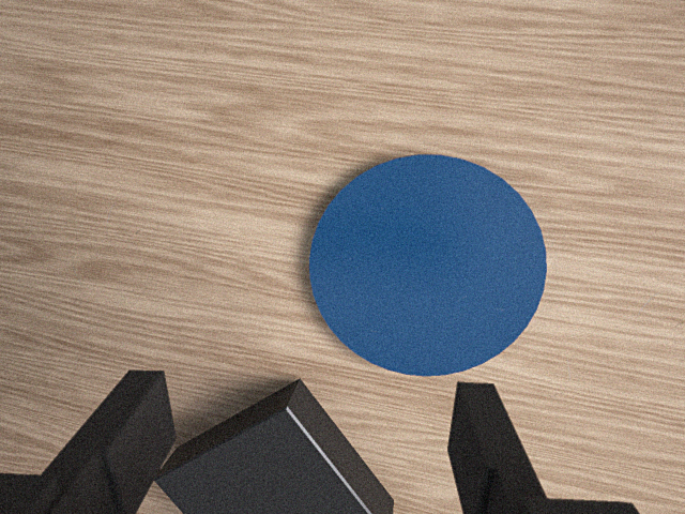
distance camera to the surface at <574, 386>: 163 mm
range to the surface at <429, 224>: 150 mm
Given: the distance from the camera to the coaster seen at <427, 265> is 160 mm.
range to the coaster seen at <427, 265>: 160 mm
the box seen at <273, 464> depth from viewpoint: 178 mm
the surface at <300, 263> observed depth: 173 mm
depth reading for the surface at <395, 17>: 141 mm
